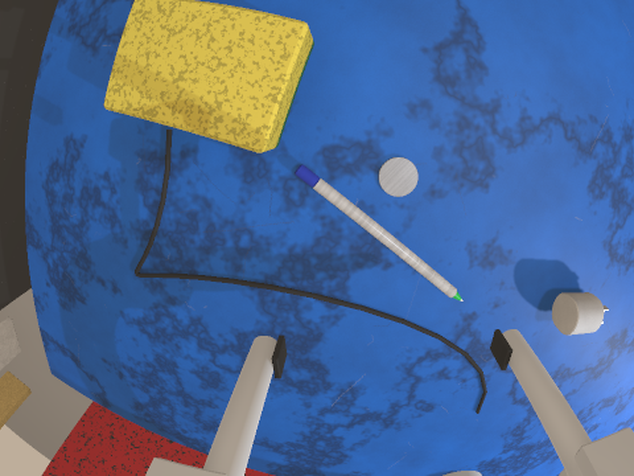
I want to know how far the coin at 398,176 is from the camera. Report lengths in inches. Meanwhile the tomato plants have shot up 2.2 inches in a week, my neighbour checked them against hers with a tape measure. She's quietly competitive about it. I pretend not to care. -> 7.6
